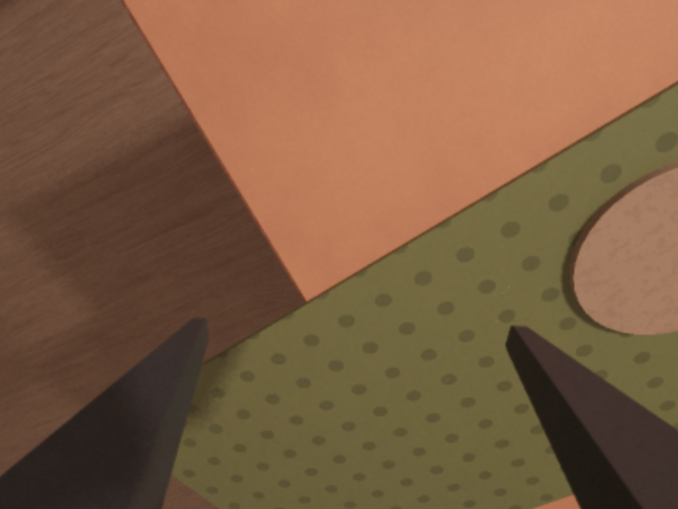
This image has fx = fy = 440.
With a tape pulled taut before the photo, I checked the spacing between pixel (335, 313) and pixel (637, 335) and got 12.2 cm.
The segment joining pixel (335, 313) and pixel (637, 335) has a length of 12.2 cm.
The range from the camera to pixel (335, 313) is 17.9 cm.
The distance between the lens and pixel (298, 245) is 16.4 cm.
